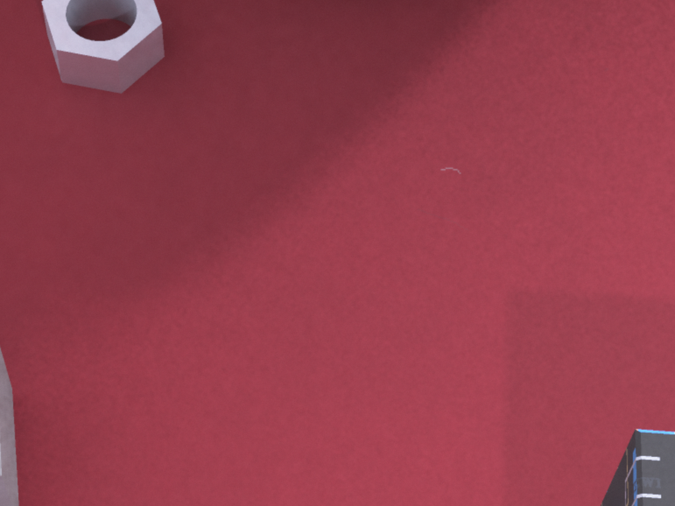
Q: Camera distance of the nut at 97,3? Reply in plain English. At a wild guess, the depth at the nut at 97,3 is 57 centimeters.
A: Roughly 42.5 centimeters.
